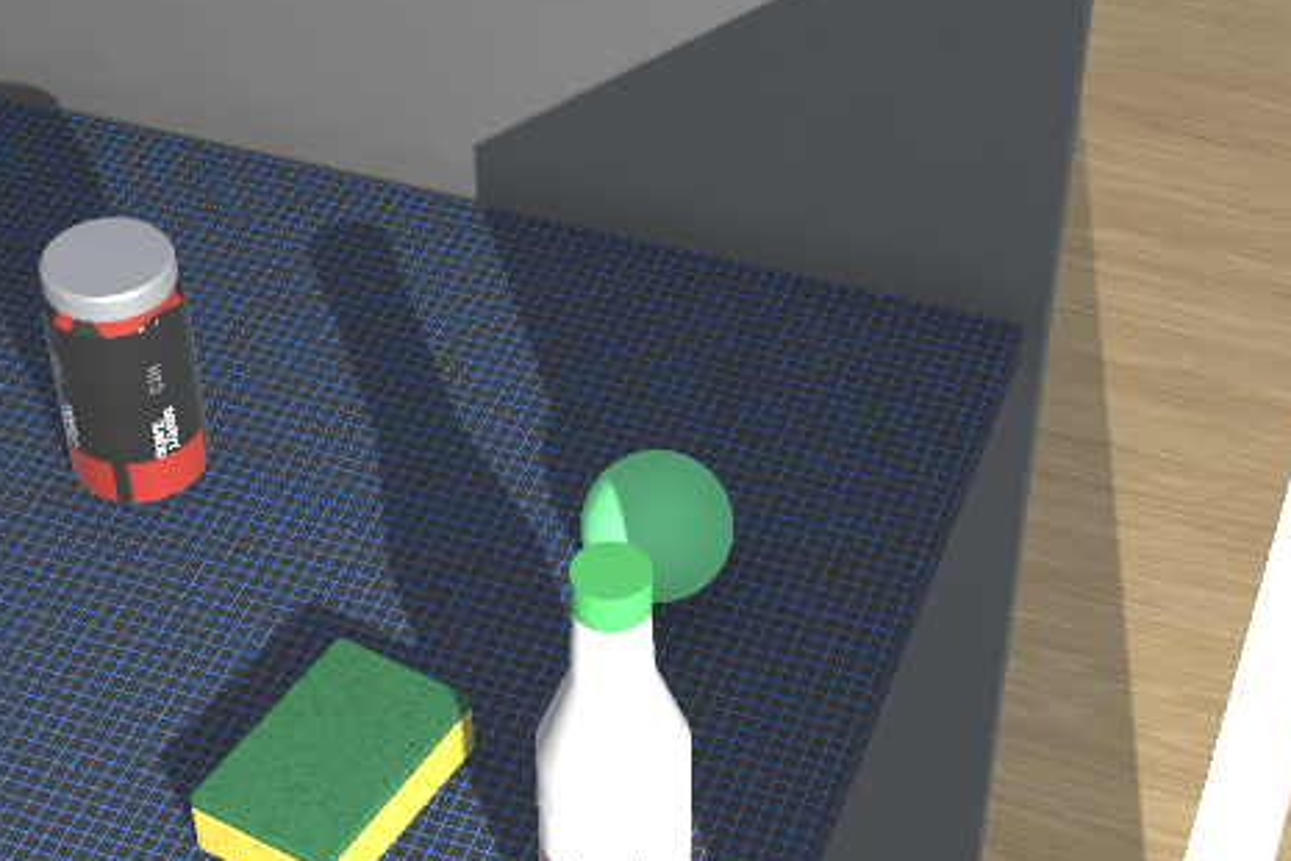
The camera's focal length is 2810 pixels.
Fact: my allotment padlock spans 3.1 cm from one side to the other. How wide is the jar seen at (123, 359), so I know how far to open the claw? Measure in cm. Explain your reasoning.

Depth ≈ 131.4 cm
Edges: (54, 374), (193, 346)
Span in the image = √((193 - 54)² + (374 - 346)²) = 142 px
Real span = depth × span in the image / focal length = 131.4 × 142 / 2810 = 6.6 cm
